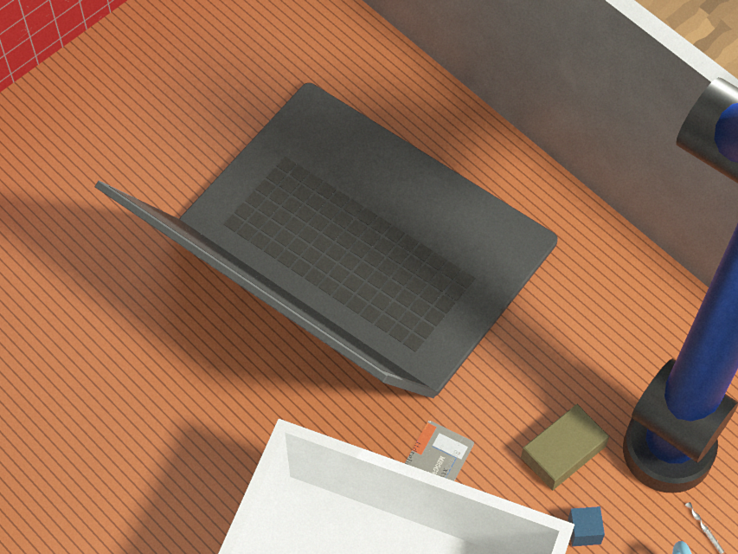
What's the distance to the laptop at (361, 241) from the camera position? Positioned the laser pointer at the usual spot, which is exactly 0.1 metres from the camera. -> It's roughly 1.8 metres from the lens.
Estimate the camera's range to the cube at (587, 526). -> Depth: 1.62 metres.
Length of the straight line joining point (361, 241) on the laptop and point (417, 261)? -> Close to 0.07 metres.
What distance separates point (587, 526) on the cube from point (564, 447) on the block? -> Somewhere around 0.09 metres.
